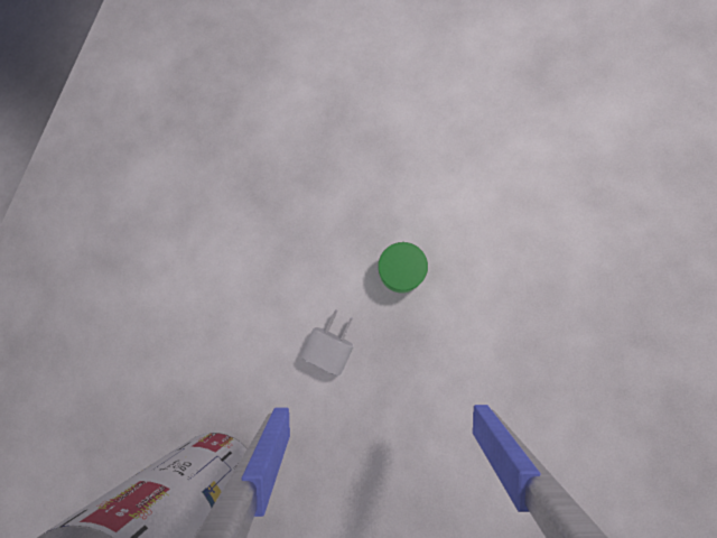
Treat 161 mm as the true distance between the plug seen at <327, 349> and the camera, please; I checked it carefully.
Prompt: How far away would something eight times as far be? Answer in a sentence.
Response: It works out to 1288 mm.

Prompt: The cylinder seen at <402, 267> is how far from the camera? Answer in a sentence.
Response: The camera is 160 mm from the cylinder seen at <402, 267>.

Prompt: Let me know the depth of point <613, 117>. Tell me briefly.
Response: 179 mm from the camera.

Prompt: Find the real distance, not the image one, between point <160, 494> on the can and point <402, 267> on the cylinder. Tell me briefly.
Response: Straight line: 140 mm.

